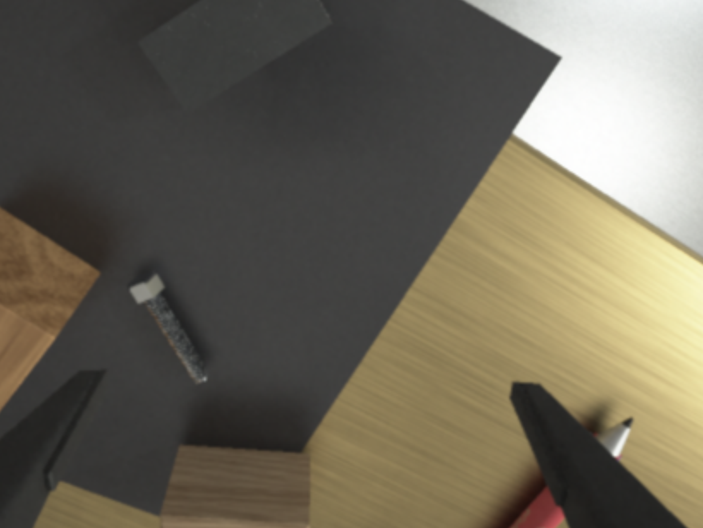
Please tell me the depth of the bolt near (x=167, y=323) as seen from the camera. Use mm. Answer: 257 mm
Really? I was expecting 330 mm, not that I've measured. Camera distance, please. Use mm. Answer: 257 mm
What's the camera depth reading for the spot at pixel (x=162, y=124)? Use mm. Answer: 226 mm
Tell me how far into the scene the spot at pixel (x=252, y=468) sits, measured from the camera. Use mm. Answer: 292 mm
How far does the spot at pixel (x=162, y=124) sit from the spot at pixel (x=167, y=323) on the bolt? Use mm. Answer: 86 mm
